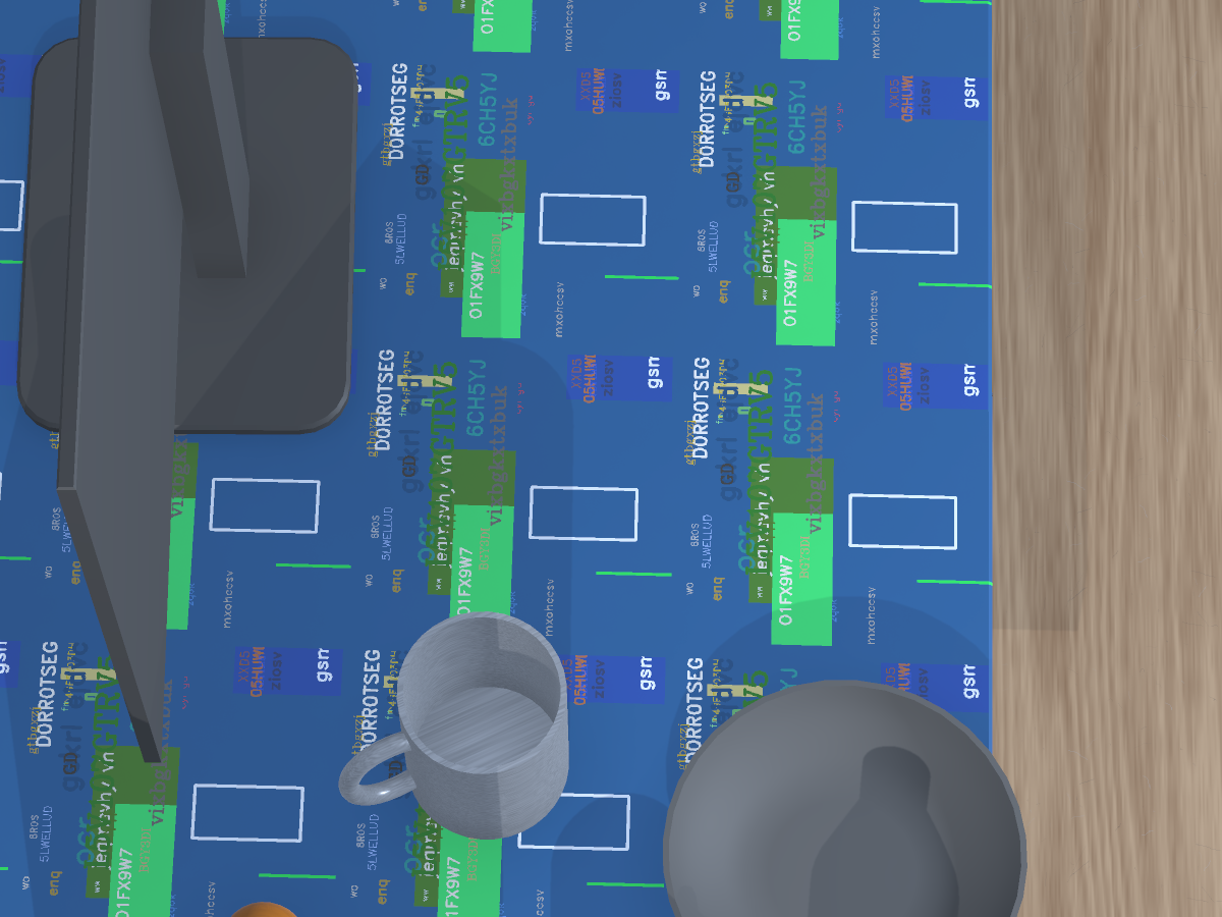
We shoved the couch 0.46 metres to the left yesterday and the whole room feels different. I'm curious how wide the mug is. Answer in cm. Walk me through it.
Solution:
Depth ≈ 226.4 cm
Edges: (397, 699), (568, 749)
Span in pixels = √((568 − 397)² + (749 − 699)²) = 178 px
Focal length ≈ 4730 px
True span = depth × span in pixels / focal length = 226.4 × 178 / 4730 = 8.5 cm
